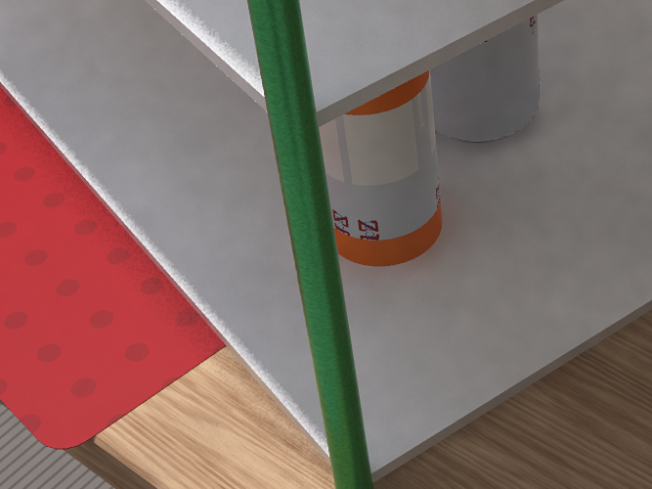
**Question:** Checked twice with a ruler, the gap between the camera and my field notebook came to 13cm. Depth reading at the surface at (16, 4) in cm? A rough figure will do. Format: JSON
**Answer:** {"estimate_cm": 77}

